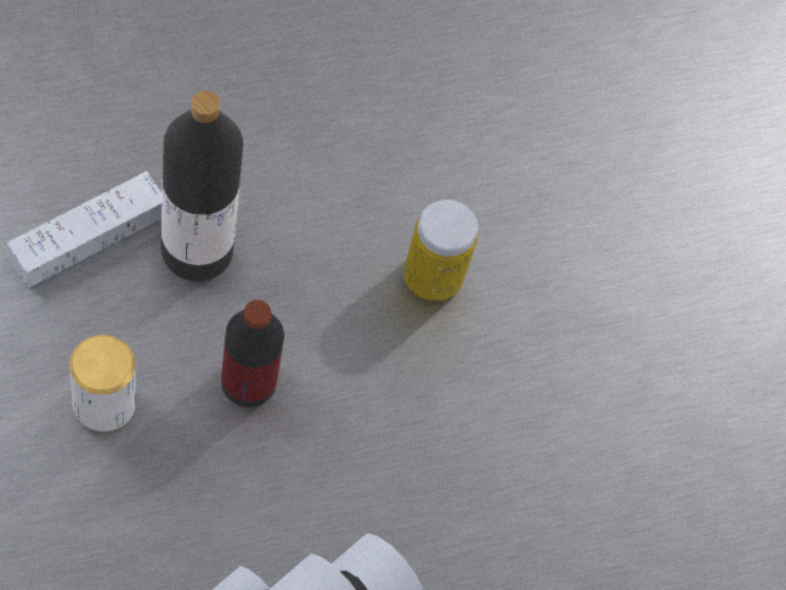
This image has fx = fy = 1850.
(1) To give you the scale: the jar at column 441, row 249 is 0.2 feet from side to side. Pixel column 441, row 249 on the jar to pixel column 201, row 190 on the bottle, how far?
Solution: 0.8 feet
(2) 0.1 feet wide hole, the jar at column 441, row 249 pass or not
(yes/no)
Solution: No
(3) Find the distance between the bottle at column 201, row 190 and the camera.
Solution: 5.8 feet
